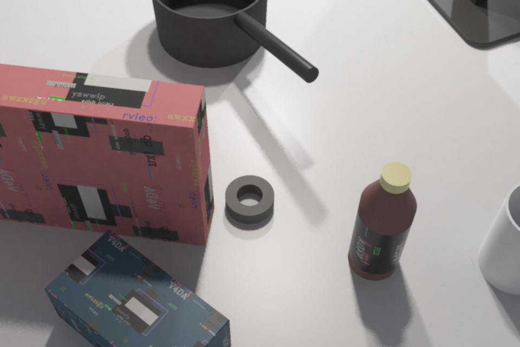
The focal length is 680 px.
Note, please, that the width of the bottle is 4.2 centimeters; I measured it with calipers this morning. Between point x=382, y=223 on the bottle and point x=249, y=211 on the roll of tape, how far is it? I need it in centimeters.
Approximately 13.7 centimeters.
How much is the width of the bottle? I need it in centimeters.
4.2 centimeters.
